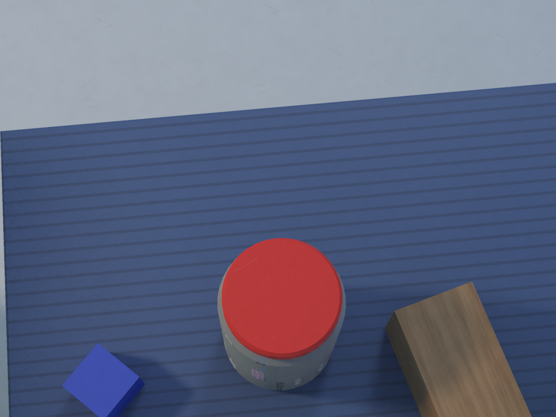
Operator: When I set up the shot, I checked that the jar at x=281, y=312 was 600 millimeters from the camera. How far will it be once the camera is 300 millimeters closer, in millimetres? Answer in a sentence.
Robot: Going by the figure you gave, it's 300 millimeters.
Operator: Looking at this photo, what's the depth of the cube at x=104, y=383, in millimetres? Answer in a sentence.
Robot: The camera is 679 millimeters from the cube at x=104, y=383.
